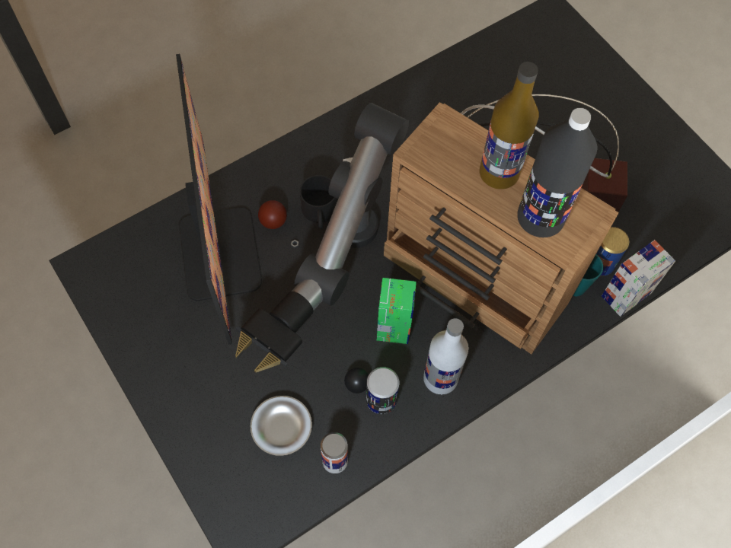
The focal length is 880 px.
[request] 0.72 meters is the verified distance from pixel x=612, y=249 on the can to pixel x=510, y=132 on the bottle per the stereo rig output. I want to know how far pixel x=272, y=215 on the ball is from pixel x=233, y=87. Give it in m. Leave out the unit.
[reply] 1.78
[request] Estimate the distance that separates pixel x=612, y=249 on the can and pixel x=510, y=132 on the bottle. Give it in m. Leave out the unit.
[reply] 0.72
